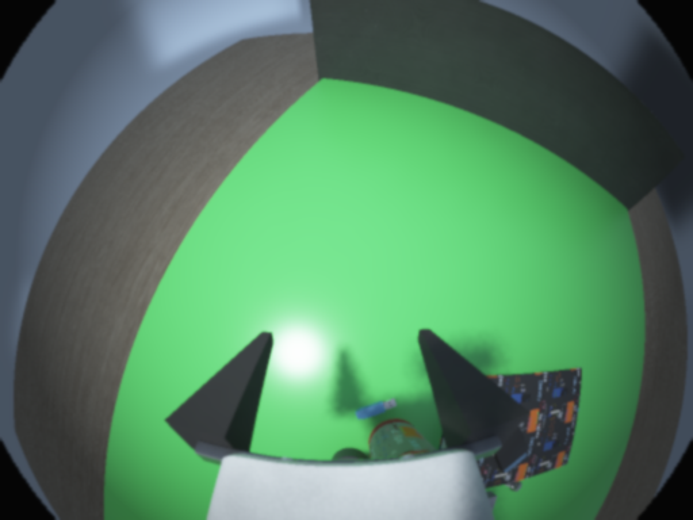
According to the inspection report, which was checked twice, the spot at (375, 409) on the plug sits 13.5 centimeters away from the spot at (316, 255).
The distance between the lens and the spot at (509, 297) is 18.7 centimeters.
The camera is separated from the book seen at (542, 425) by 12.3 centimeters.
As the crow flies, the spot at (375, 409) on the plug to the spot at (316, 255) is 13.5 centimeters.
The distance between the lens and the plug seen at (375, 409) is 15.1 centimeters.
